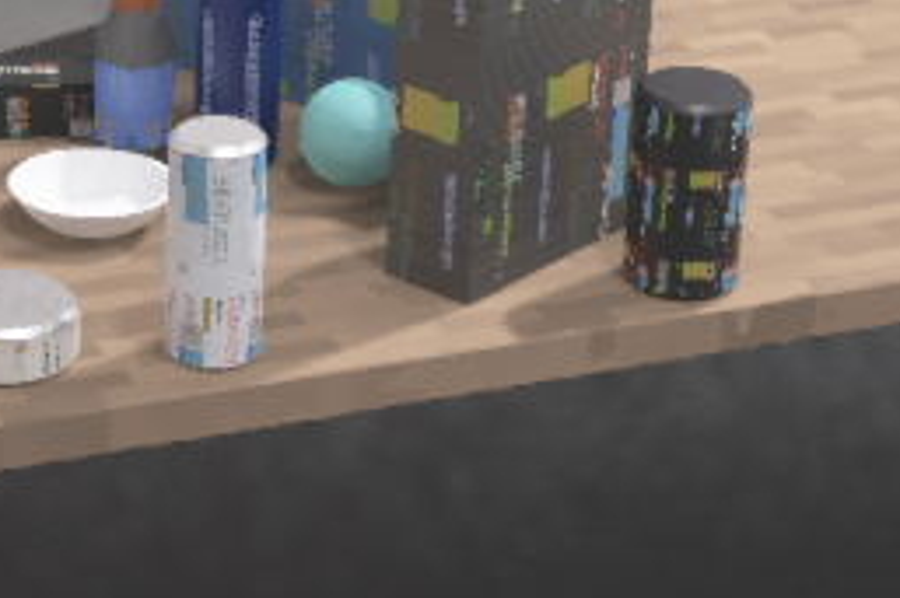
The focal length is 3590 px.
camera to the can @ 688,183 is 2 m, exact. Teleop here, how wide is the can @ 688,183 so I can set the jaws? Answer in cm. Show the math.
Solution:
Distance from the camera = 200.0 cm (your figure)
Opposite edges: (628, 179), (743, 187)
Apparent size = √((743 − 628)² + (187 − 179)²) = 115 px
True size = distance from the camera × apparent size / focal length = 200.0 × 115 / 3590 = 6.4 cm
